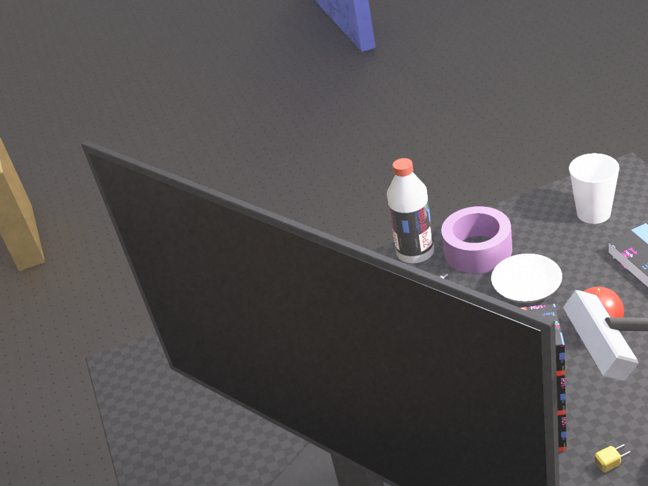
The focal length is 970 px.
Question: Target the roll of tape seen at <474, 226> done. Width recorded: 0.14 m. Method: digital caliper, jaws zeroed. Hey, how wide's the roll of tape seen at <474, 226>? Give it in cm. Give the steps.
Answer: True span ≈ 14.0 cm (from the question)
No estimate is needed, so the answer is 14.0 cm.
